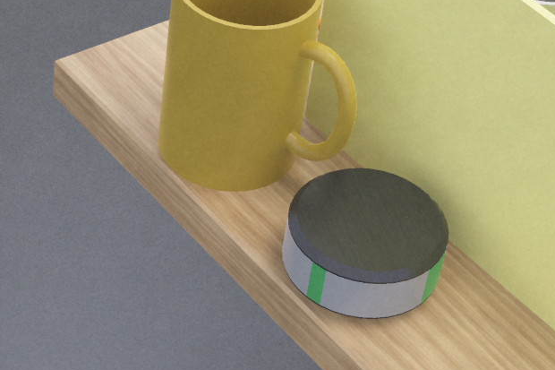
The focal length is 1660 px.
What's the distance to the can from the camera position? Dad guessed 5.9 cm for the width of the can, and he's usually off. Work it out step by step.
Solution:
True size: about 8.3 cm
Endpoints: (286, 229), (443, 257)
Apparent size = sqrt((443 - 286)^2 + (257 - 229)^2) = 159 px
Depth = focal length * true size / apparent size = 1660 * 8.3 / 159 = 86.7 cm
